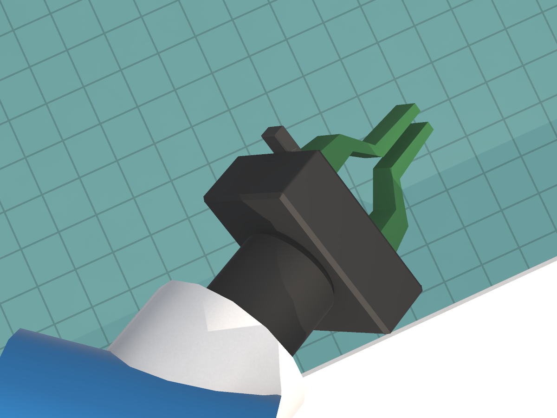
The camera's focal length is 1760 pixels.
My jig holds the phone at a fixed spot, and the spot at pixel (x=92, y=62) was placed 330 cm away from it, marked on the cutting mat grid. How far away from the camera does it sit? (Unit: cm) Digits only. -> 330
